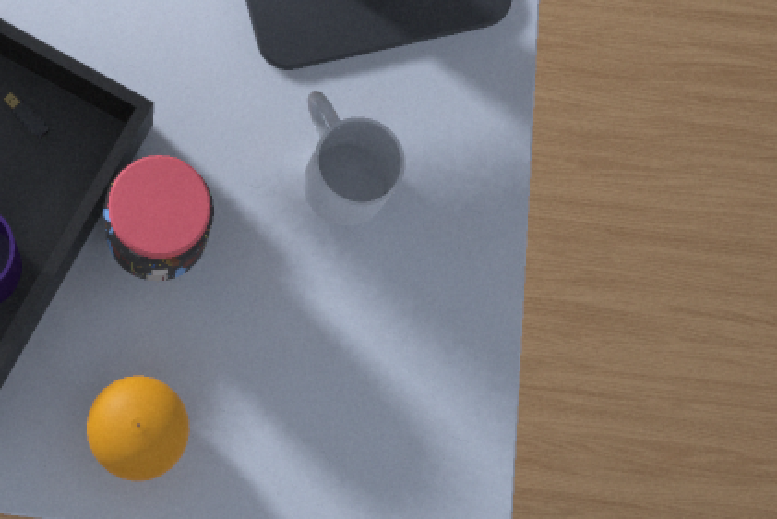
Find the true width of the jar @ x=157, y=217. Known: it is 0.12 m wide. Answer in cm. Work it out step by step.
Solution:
Real size ≈ 12.0 cm, as given
There's nothing to calculate: the width is 12.0 cm.
